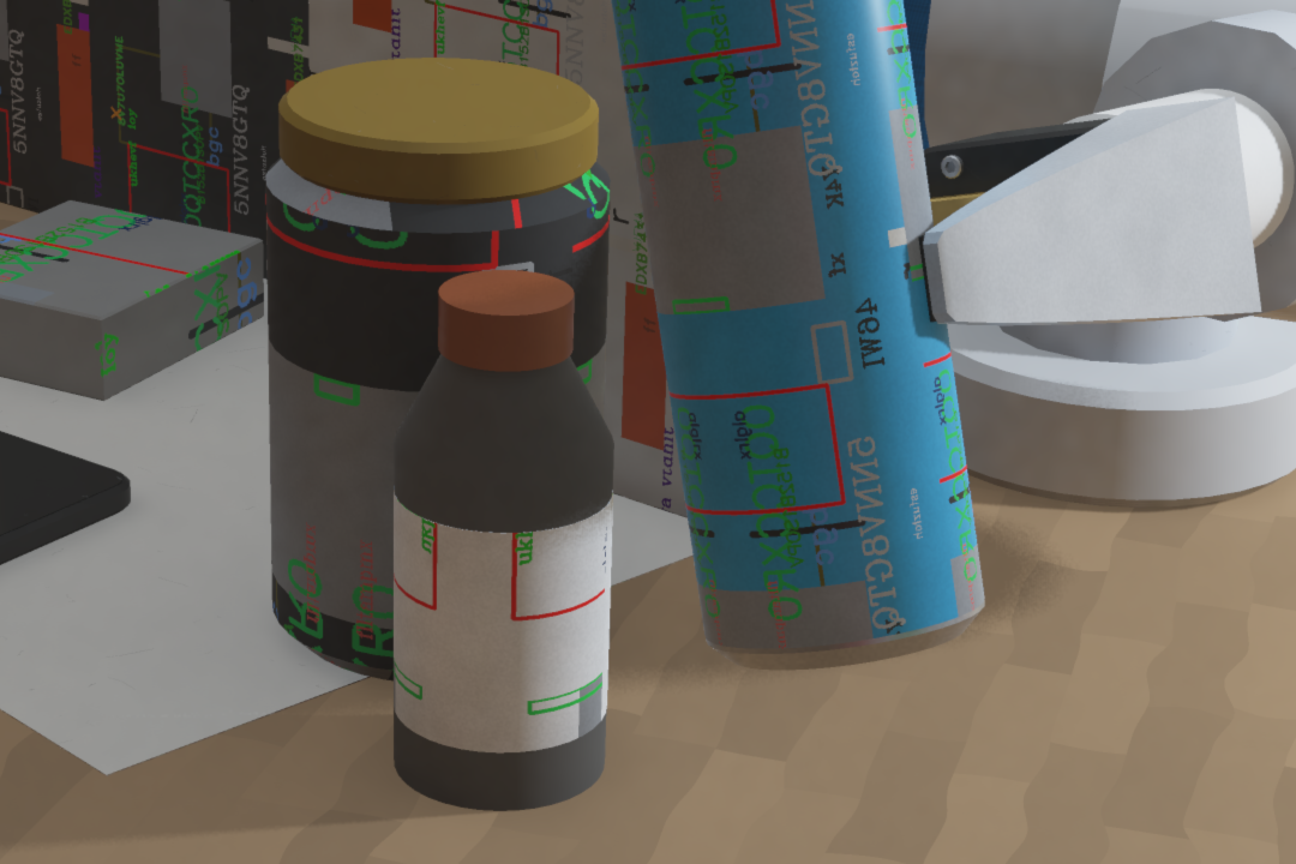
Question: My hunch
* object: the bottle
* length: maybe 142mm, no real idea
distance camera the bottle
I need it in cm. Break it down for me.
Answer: Physical size ≈ 12.3 cm
Edges: (504, 270), (504, 810)
Size in pixels = 810 − 270 = 540 px
Focal length ≈ 3170 px
Distance = focal length × physical size ÷ size in pixels = 3170 × 12.3 ÷ 540 = 72.2 cm
